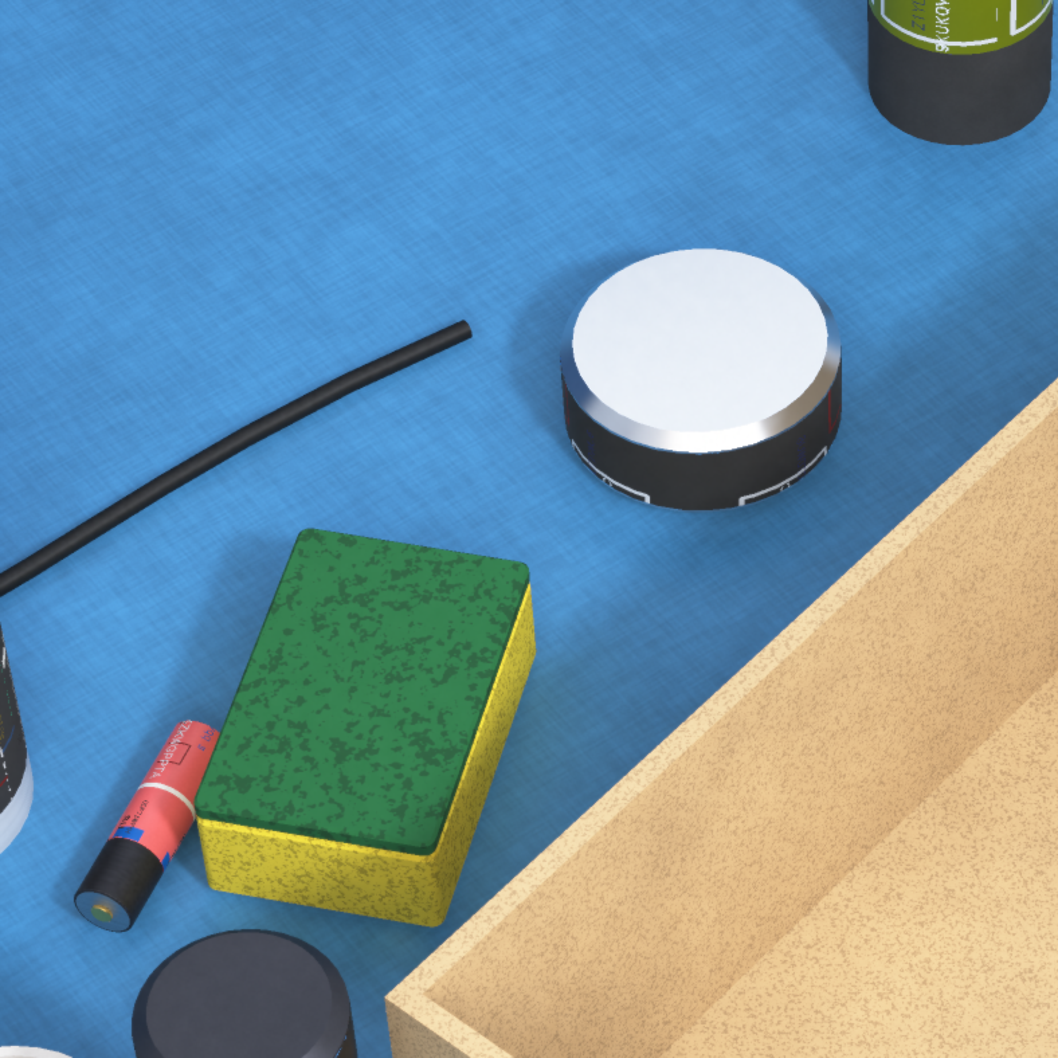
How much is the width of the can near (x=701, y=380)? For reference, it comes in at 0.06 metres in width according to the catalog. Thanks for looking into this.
0.06 metres
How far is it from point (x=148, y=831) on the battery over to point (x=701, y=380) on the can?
0.16 metres
